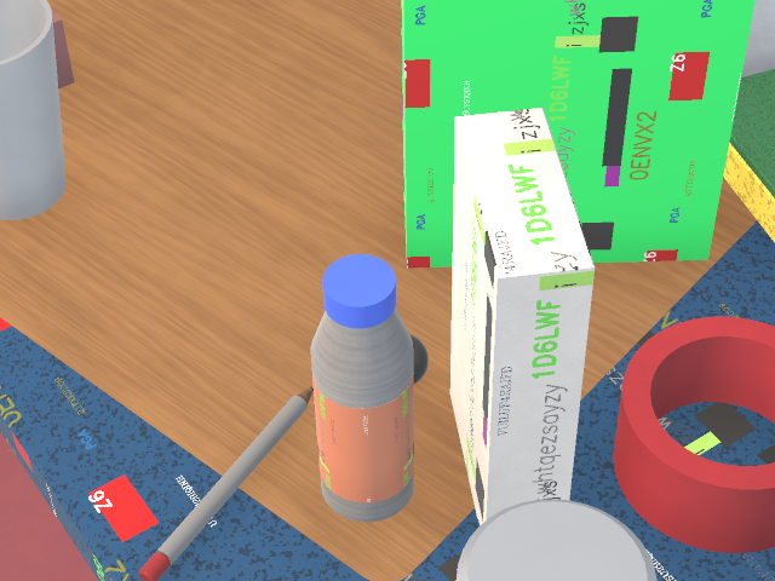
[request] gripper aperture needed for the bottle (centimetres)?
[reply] roughly 4.3 cm
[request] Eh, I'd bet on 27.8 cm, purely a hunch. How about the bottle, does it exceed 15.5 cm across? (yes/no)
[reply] no
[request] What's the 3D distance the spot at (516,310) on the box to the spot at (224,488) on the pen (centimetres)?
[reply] roughly 20 cm
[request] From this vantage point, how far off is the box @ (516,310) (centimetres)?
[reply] roughly 61.5 cm
